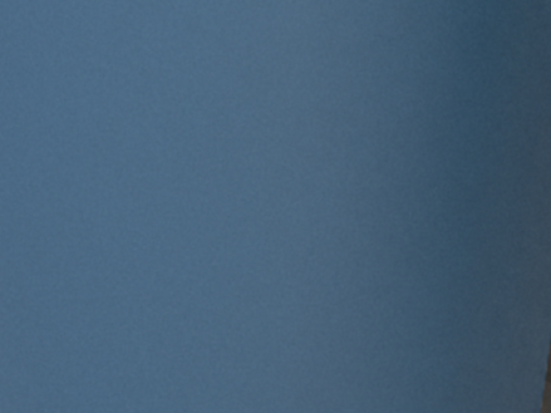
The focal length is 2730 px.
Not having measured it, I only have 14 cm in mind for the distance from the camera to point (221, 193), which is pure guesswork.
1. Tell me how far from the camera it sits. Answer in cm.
26.5 cm
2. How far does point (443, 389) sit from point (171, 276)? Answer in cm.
3.4 cm
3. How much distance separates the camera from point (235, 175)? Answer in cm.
26.4 cm
